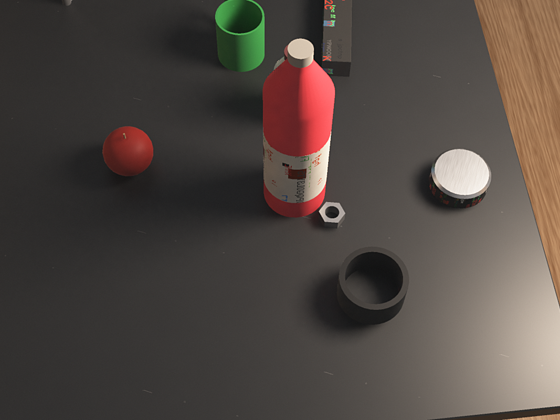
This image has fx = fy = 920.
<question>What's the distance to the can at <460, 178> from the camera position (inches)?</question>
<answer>51.1 inches</answer>
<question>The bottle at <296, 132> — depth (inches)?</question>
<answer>44.3 inches</answer>
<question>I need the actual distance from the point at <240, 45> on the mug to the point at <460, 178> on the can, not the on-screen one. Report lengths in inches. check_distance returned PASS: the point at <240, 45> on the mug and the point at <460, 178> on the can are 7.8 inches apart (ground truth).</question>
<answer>7.8 inches</answer>
